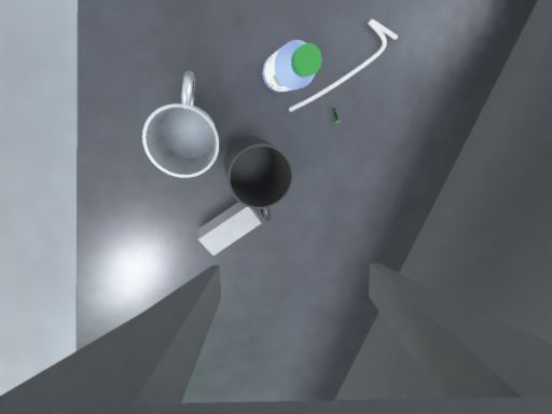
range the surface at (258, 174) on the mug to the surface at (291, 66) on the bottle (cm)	17.7
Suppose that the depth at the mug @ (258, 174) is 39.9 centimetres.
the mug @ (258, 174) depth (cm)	39.9
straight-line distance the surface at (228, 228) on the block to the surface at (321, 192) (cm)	18.4
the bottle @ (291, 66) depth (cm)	25.9
